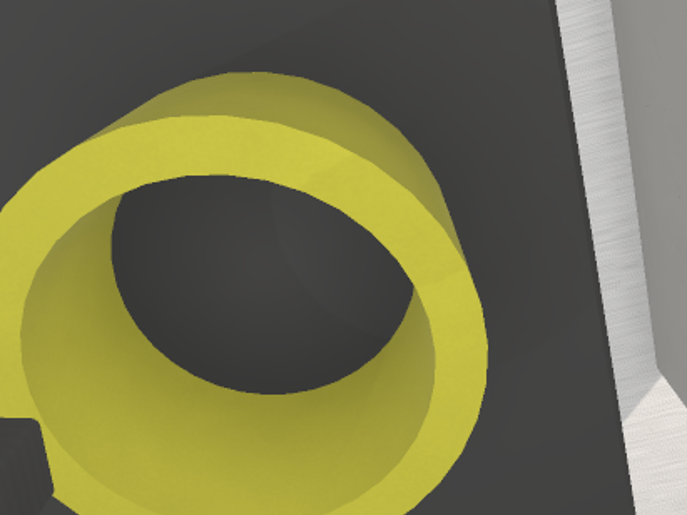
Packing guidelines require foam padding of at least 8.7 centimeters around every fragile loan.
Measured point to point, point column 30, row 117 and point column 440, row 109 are 9.3 centimeters apart.
